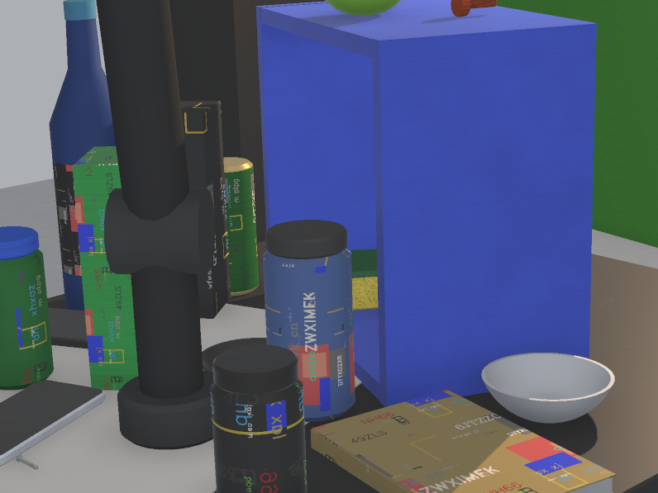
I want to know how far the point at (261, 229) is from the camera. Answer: 304.2 centimeters
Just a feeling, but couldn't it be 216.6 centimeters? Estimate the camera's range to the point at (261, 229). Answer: 304.2 centimeters
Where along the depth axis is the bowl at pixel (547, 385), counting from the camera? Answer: 103.3 centimeters
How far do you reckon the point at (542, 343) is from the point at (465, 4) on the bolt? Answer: 28.6 centimeters
